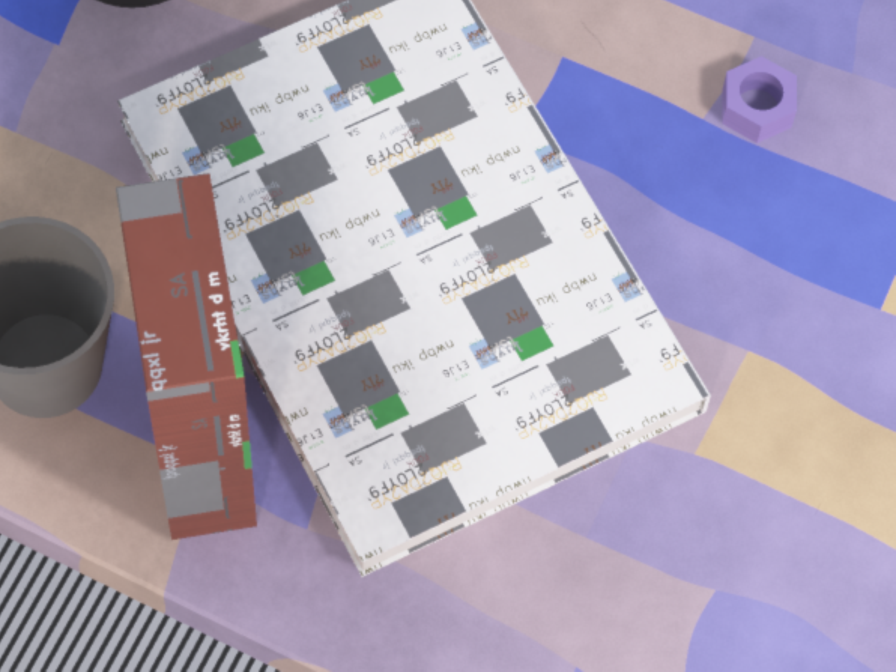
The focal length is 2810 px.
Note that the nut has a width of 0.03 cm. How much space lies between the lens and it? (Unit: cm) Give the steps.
0.03 cm can't be right, so I'll go by the picture.
Actual span ≈ 3.3 cm
Endpoints: (723, 99), (796, 99)
Apparent span = 796 − 723 = 73 px
Depth = focal length × actual span / apparent span = 2810 × 3.3 / 73 = 127.0 cm
